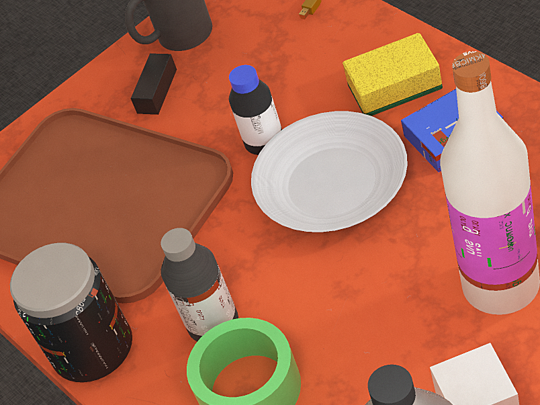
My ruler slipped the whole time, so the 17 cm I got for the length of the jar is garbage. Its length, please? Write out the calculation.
Distance: about 125.7 cm
Endpoints: (34, 251), (108, 374)
Apparent size = sqrt((108 - 34)^2 + (374 - 251)^2) = 144 px
Focal length: about 1290 px
Actual size = distance * apparent size / focal length = 125.7 * 144 / 1290 = 14.0 cm
